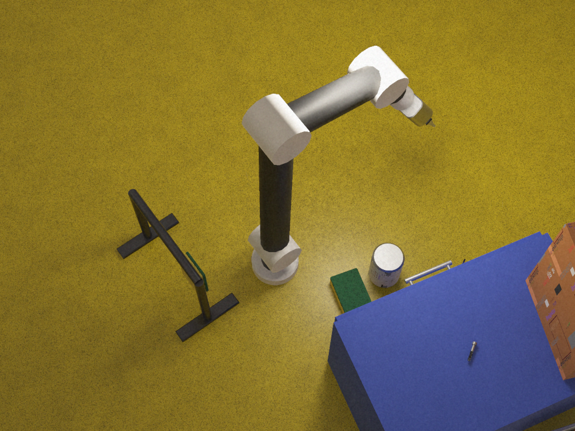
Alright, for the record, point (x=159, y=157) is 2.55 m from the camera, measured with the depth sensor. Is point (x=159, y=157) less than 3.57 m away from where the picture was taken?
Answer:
yes
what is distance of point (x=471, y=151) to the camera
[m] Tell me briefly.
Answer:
The camera is 2.56 m from point (x=471, y=151).
